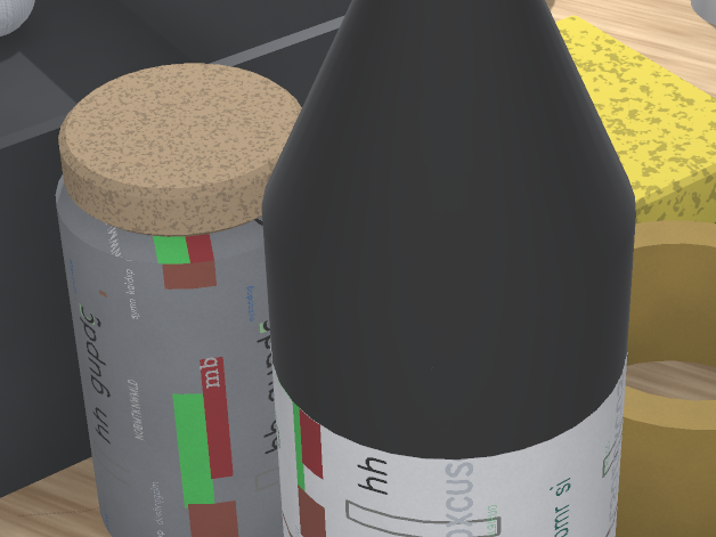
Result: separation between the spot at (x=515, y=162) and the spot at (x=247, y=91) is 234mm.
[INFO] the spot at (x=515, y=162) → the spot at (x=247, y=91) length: 234mm.
